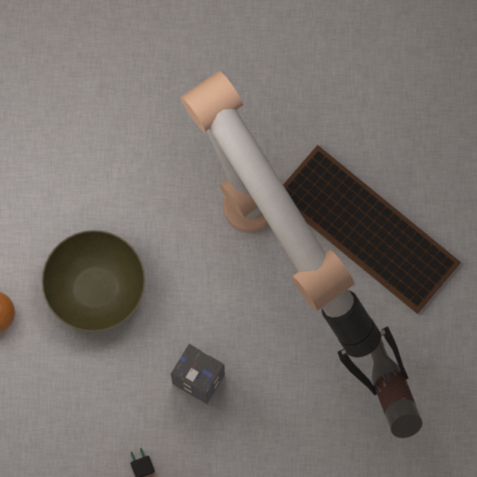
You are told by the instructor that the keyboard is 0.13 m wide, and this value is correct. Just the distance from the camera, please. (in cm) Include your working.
Physical size = 13.0 cm, as given
Edges: (345, 255), (388, 203)
Size in pixels = √((388 − 345)² + (255 − 203)²) = 67 px
Focal length ≈ 2790 px
Distance from the camera = focal length × physical size / size in pixels = 2790 × 13.0 / 67 = 541.3 cm
